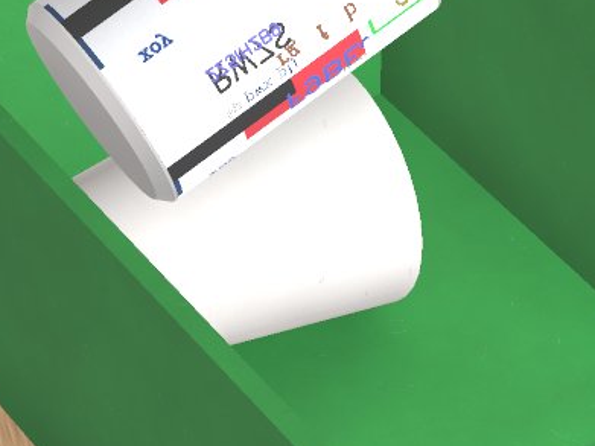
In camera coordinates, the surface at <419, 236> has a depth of 1102 mm.
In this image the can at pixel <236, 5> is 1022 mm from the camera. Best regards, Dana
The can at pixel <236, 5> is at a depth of 1022 mm.
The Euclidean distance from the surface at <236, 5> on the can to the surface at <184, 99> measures 32 mm.
